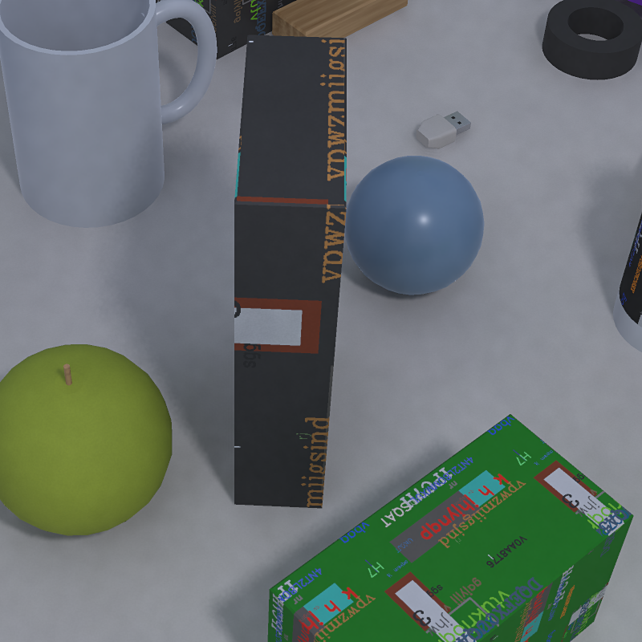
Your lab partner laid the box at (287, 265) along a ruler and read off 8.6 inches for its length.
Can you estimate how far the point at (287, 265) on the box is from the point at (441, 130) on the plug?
about 12.6 inches
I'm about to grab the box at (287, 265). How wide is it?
about 1.6 inches
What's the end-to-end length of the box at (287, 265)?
8.6 inches
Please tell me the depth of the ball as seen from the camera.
about 27.4 inches
